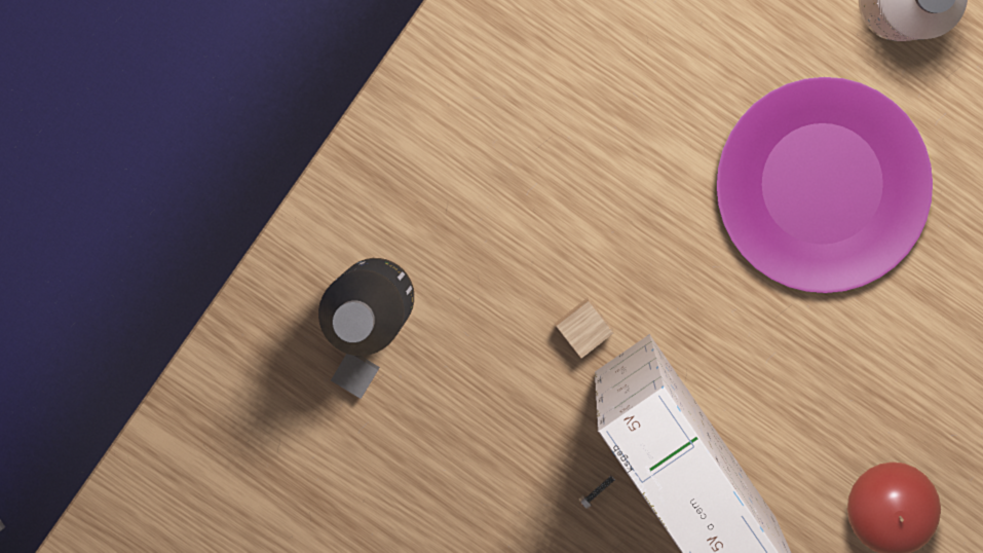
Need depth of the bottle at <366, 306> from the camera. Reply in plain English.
I'd say 1.66 metres.
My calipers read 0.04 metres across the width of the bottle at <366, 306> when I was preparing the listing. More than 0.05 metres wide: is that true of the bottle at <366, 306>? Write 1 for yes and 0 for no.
0
